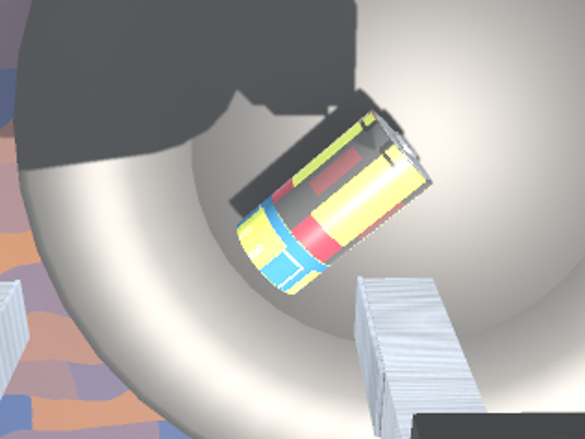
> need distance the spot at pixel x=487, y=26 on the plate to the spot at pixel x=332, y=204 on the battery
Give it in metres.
About 0.065 m.
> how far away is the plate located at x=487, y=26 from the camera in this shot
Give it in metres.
About 0.213 m.
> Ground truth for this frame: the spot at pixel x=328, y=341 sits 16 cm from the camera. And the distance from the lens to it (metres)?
0.16 m.
